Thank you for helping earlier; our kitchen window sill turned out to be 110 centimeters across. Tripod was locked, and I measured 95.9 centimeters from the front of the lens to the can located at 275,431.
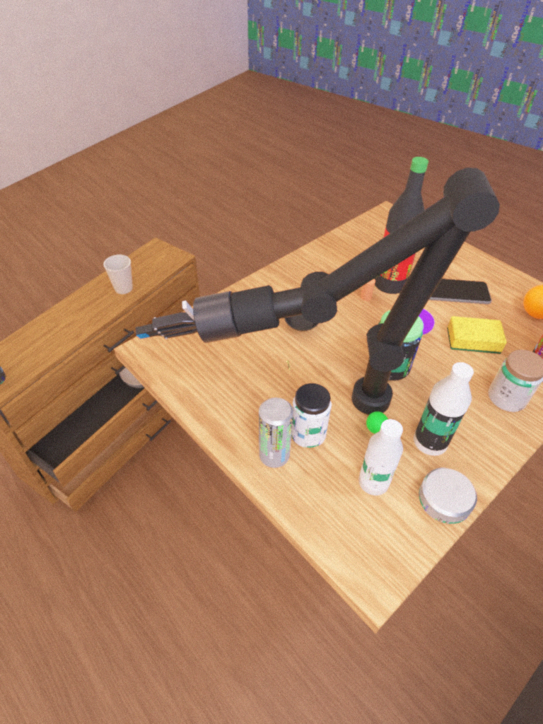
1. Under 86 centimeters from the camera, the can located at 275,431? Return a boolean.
False
